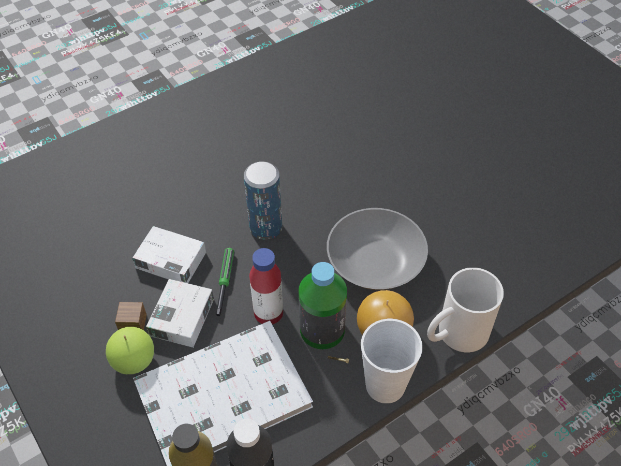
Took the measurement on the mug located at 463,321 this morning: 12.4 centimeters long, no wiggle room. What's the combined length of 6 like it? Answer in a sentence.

That comes to 74.4 centimeters.

